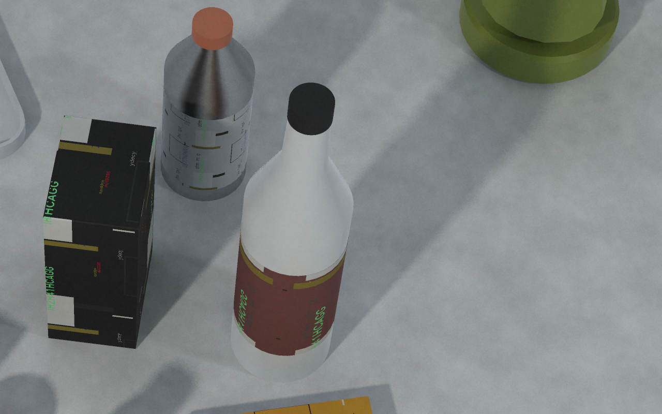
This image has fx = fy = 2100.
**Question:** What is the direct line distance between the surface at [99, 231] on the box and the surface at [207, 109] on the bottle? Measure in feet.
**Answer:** 0.5 ft

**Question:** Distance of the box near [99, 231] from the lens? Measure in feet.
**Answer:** 4.8 ft

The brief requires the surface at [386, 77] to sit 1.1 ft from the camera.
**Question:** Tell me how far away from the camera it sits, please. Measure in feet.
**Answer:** 5.8 ft

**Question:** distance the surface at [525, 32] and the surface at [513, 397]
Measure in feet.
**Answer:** 1 ft

